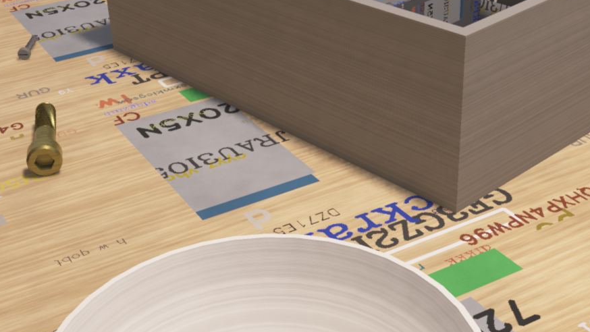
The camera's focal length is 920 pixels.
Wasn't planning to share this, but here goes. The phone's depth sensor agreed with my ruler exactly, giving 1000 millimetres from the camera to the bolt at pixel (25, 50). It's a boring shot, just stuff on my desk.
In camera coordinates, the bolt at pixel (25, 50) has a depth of 1000 millimetres.
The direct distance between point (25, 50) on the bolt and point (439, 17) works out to 448 millimetres.
